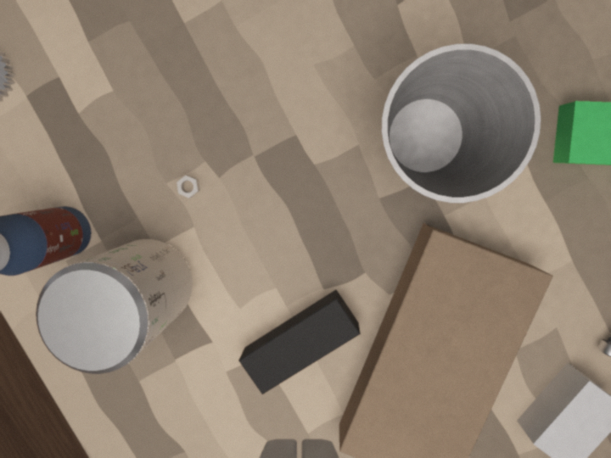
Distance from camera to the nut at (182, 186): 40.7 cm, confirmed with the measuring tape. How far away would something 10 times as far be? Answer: 407 cm.
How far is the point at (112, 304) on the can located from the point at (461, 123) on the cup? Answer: Roughly 28.6 cm.
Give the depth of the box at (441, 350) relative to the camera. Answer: Roughly 37.4 cm.
